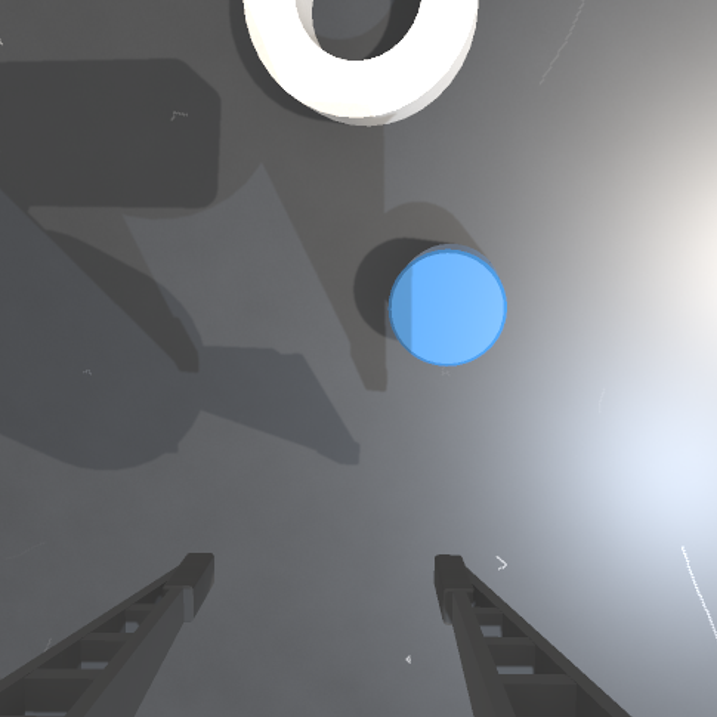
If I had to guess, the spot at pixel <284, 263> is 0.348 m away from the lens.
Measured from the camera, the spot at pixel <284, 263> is 0.201 m away.
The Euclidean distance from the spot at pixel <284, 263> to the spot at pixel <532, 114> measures 0.082 m.
